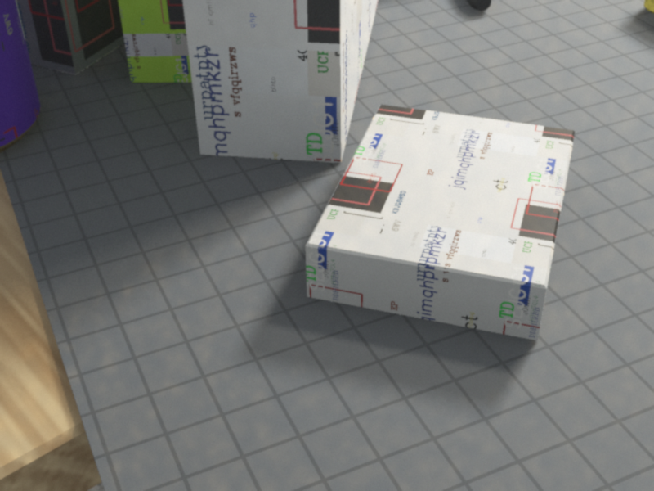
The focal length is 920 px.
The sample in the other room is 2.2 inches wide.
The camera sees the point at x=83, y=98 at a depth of 16.1 inches.
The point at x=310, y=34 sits 13 inches from the camera.
